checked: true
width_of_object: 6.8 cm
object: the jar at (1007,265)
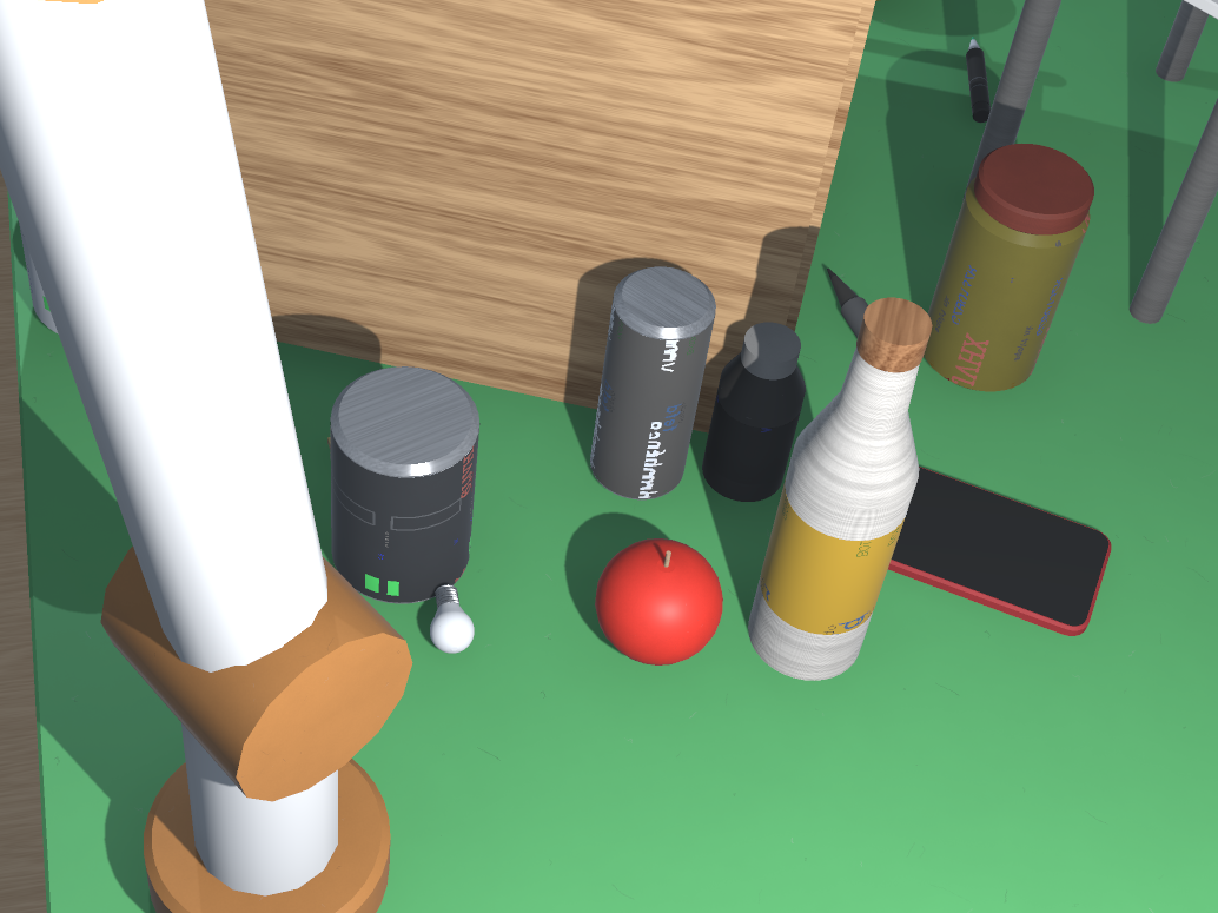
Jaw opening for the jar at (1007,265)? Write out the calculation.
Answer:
True span ≈ 6.8 cm (your figure)
So the width is 6.8 cm.
